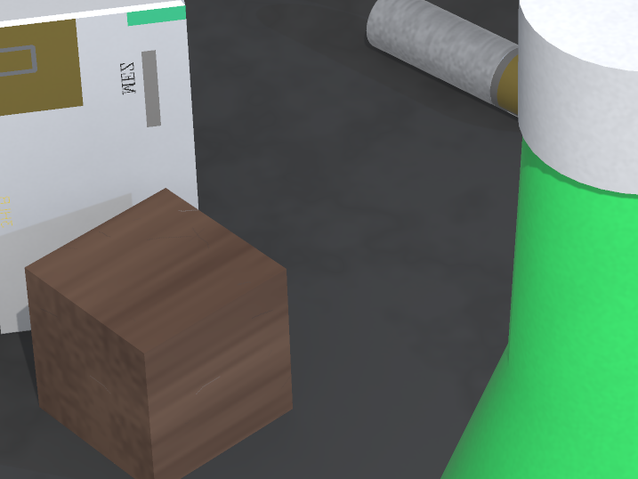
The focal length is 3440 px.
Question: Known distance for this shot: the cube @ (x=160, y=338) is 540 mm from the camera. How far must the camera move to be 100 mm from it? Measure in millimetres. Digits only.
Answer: 440

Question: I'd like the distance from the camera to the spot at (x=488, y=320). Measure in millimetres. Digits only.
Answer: 588

